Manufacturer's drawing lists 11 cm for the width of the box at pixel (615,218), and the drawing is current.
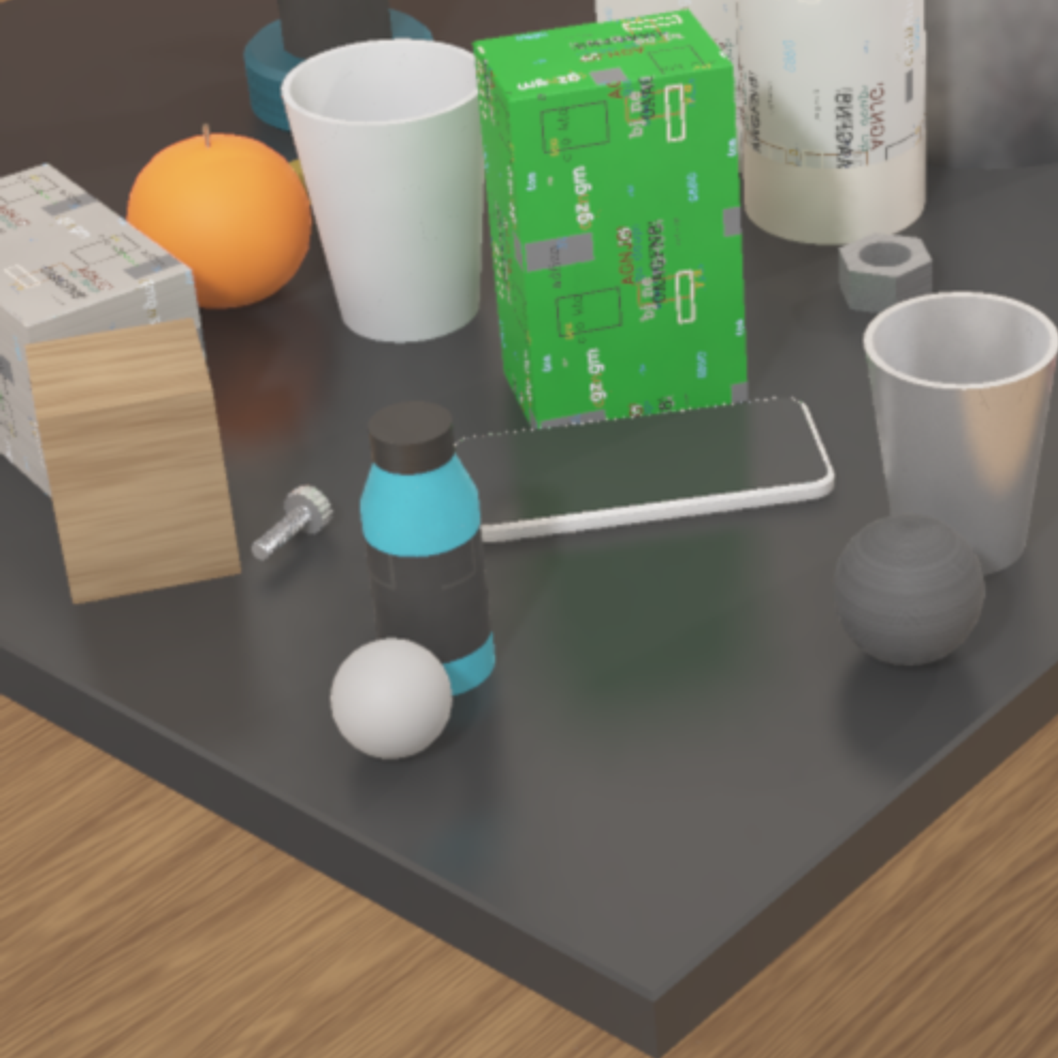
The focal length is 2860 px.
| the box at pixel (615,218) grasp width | 11 cm |
